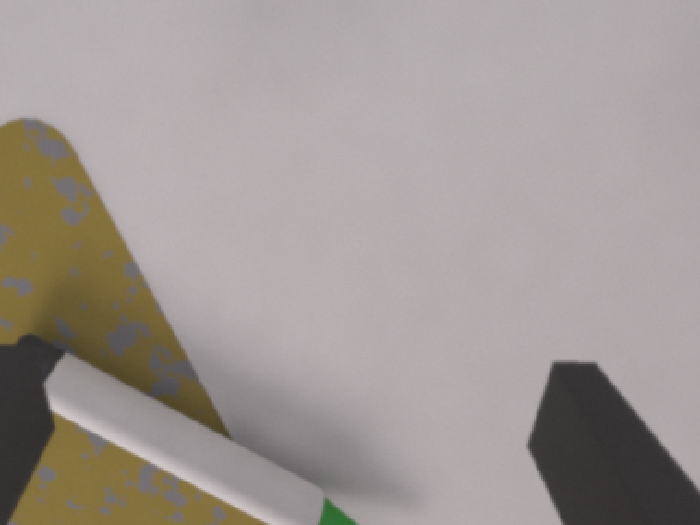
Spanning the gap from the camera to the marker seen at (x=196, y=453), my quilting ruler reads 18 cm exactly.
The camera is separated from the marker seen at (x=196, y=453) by 18 cm.
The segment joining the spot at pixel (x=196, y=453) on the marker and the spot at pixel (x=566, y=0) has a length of 17 cm.
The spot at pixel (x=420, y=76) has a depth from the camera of 14 cm.
